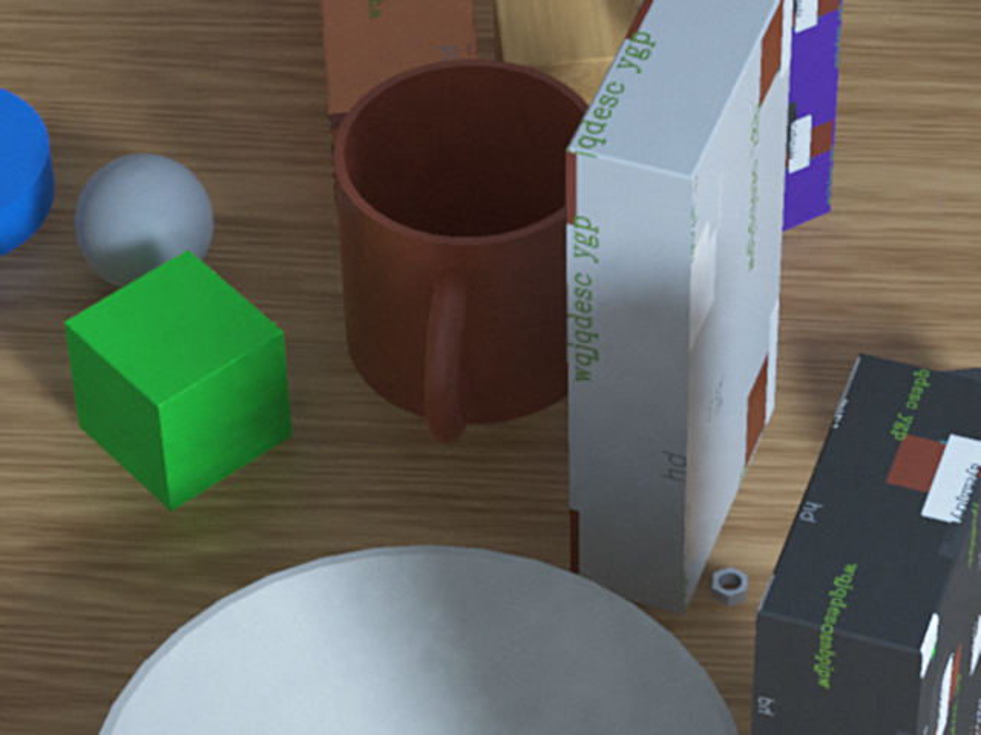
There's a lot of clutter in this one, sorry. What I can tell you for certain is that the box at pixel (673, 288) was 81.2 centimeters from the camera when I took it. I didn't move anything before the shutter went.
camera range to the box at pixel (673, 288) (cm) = 81.2
